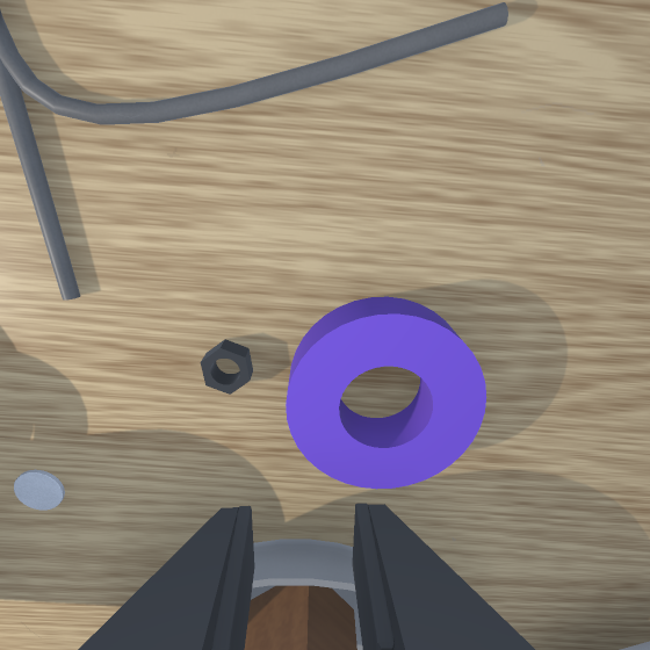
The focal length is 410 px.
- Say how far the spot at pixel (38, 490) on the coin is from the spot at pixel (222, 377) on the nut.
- 3.8 in
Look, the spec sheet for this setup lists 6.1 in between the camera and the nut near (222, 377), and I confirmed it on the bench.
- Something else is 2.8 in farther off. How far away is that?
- 8.9 in
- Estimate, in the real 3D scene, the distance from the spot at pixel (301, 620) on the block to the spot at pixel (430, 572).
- 5.3 in
